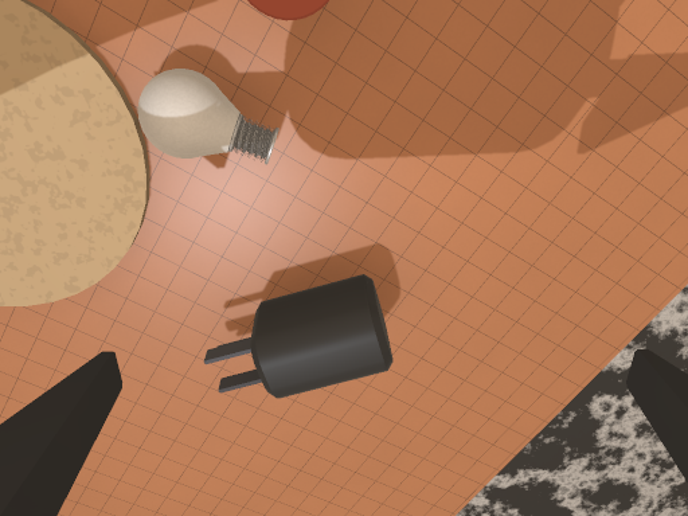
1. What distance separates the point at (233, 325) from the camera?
20.5 cm
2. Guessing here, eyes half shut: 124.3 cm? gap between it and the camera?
20.5 cm
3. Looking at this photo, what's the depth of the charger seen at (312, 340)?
17 cm
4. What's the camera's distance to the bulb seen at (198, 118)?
14.8 cm
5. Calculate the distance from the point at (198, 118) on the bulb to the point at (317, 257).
6.7 cm
